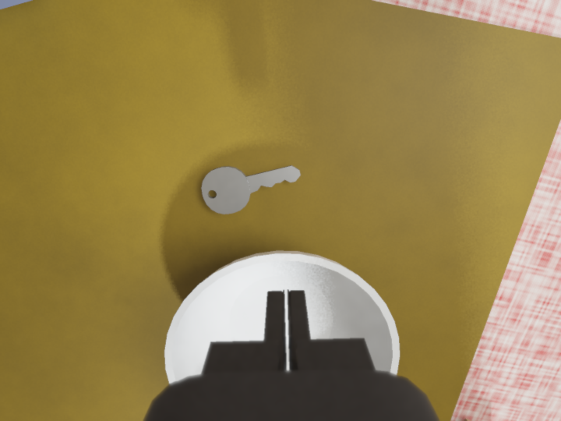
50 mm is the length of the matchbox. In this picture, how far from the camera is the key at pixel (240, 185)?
164 mm.
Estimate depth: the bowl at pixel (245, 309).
180 mm.
